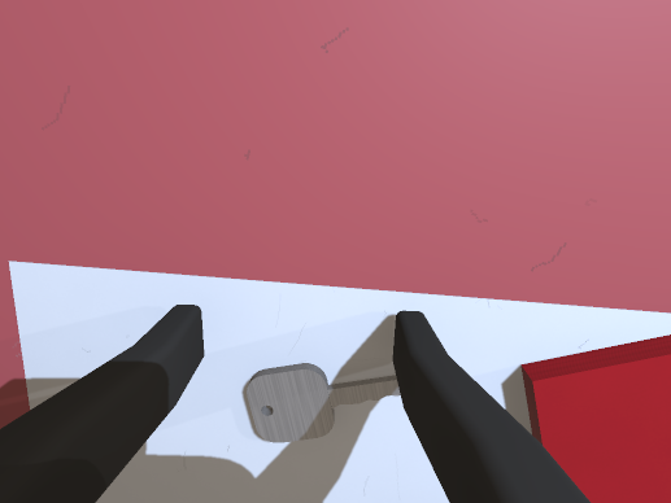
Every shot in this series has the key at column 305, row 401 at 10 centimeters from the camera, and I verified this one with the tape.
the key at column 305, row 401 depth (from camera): 10 centimeters
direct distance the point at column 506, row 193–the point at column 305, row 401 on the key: 6.6 centimeters
